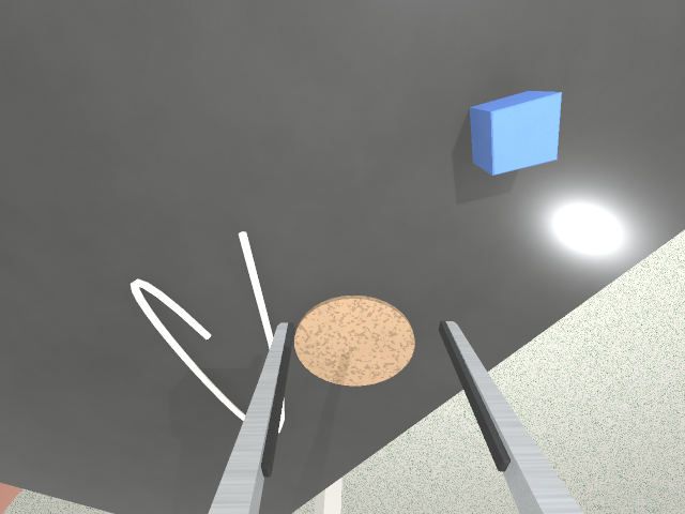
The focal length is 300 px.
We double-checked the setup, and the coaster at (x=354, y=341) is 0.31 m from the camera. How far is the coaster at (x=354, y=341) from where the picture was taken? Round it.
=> 0.31 m
